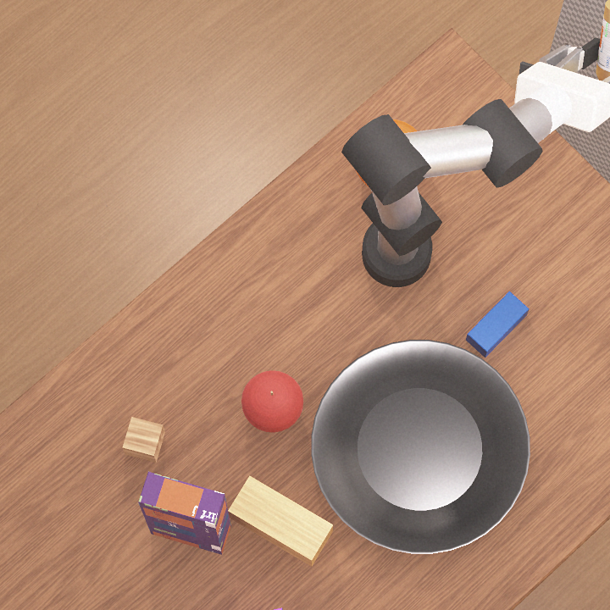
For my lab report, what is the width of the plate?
around 0.24 metres

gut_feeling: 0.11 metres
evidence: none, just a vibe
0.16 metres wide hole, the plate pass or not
no

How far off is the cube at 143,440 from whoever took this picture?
around 2.24 metres

